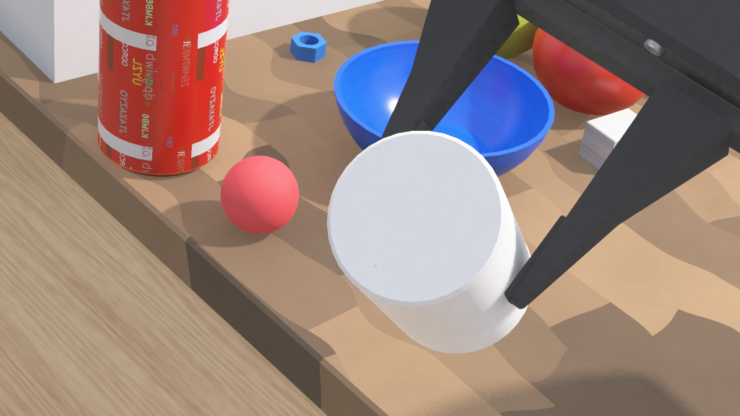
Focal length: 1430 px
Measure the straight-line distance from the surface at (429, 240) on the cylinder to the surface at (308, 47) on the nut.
About 56.6 centimetres
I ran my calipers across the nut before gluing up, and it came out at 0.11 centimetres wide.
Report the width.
That 0.11 centimetres doesn't fit this picture. I'd estimate 2.2 centimetres.
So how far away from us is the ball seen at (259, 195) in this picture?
About 70.9 centimetres
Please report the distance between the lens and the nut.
About 88.1 centimetres
